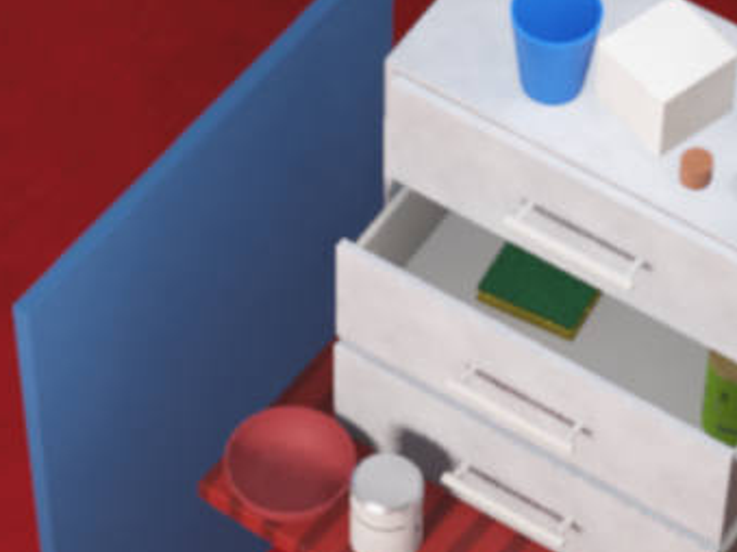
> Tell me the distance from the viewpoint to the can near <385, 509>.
The depth is 4.2 metres.
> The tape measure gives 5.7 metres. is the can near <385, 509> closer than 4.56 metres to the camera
no
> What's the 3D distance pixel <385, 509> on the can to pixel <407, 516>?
Straight line: 0.04 metres.
